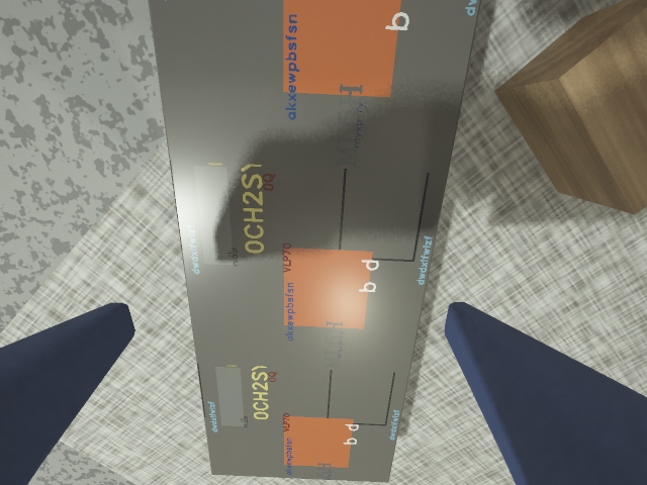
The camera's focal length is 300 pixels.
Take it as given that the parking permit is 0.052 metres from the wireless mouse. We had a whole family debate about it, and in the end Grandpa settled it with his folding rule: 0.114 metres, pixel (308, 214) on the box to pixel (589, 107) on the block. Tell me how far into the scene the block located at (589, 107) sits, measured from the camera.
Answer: 0.11 metres
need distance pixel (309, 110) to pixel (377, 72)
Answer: 0.03 metres
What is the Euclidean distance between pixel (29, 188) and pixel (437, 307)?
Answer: 0.25 metres
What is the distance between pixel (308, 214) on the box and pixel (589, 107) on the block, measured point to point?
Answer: 0.114 metres
